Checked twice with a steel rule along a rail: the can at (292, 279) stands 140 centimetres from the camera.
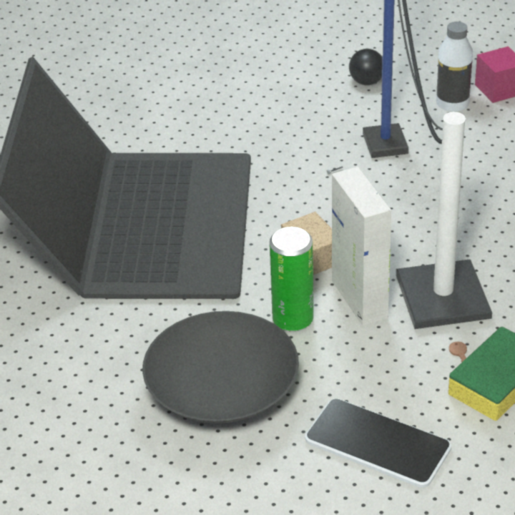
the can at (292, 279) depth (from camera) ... 140 centimetres
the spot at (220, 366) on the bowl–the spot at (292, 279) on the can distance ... 11 centimetres
